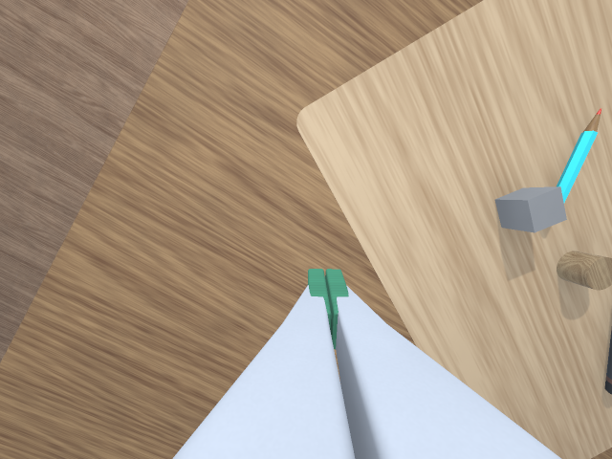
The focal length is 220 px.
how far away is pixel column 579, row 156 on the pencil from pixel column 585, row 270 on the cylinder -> 10 cm
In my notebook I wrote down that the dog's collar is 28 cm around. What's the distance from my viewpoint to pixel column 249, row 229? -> 19 cm
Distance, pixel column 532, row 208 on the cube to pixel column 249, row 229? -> 23 cm
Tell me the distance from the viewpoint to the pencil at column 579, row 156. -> 19 cm
